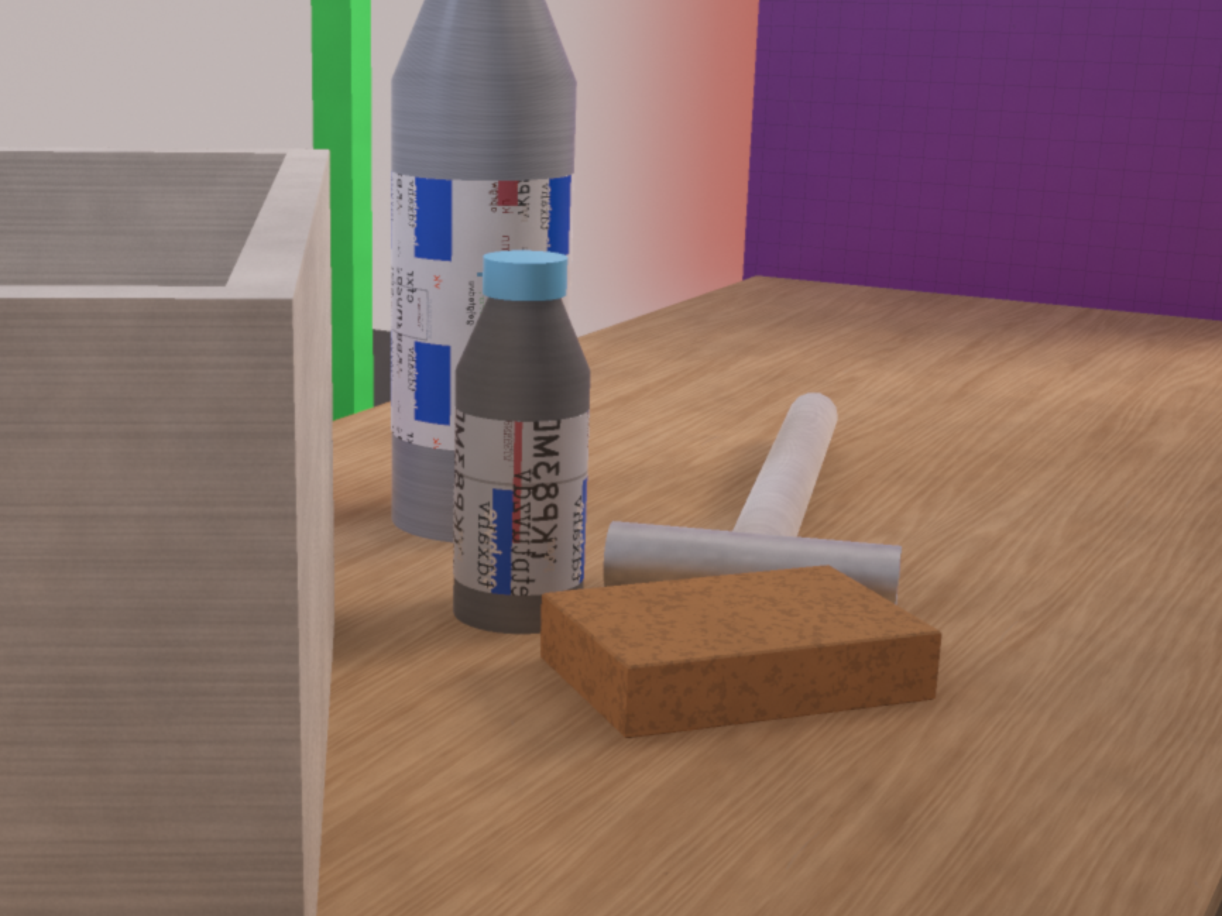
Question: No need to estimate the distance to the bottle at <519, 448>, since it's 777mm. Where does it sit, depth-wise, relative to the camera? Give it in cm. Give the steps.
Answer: Distance from the camera ≈ 77.7 cm, as given
So the depth is 77.7 cm.
